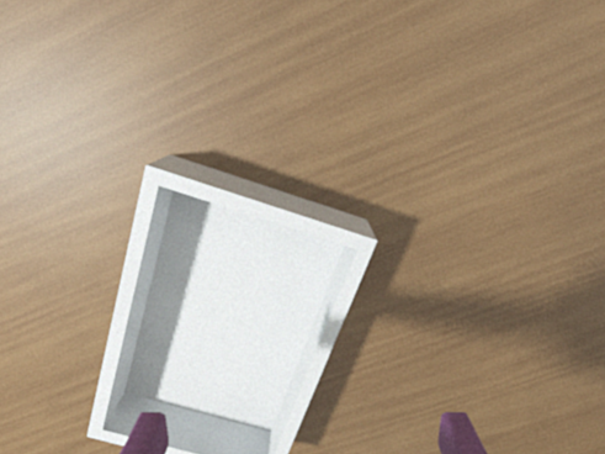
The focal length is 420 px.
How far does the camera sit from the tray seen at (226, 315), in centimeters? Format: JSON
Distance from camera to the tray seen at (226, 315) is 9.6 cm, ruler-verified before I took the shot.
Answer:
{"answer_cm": 9.6}
